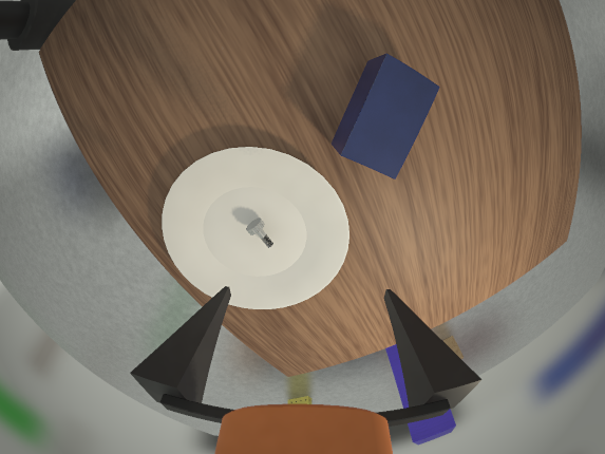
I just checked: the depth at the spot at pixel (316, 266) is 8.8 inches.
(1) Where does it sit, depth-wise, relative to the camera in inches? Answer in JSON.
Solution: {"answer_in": 8.8}
